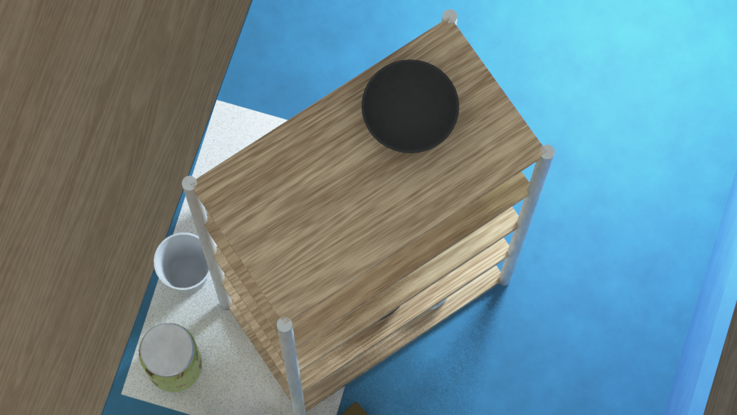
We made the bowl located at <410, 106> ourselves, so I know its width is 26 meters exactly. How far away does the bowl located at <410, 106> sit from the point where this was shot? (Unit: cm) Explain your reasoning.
26 meters can't be right, so I'll go by the picture.
Real size ≈ 11.6 cm
Endpoints: (361, 106), (459, 106)
Apparent size = 459 − 361 = 98 px
Focal length ≈ 2090 px
Distance = focal length × real size / apparent size = 2090 × 11.6 / 98 = 247.4 cm
